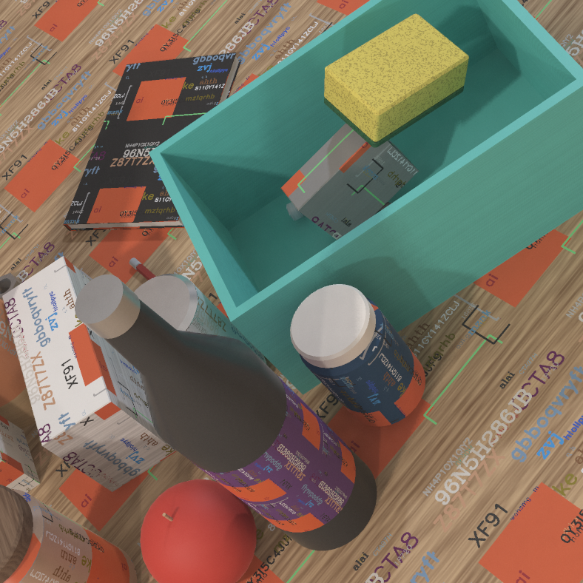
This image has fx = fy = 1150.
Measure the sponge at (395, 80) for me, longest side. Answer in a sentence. I'd put the sponge at (395, 80) at 102 millimeters.
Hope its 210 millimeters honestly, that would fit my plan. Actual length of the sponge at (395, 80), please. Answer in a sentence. It comes to about 102 millimeters.
